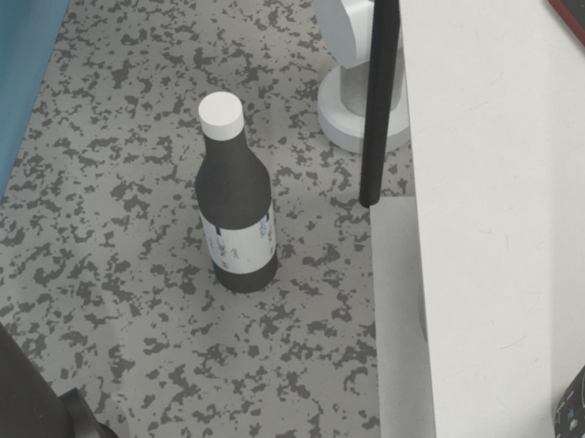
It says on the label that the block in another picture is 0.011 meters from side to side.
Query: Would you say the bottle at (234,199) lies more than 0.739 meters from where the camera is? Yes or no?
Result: no
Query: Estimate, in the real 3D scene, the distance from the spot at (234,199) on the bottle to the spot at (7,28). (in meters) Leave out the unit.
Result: 0.396
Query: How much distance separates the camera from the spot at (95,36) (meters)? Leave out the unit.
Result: 0.922
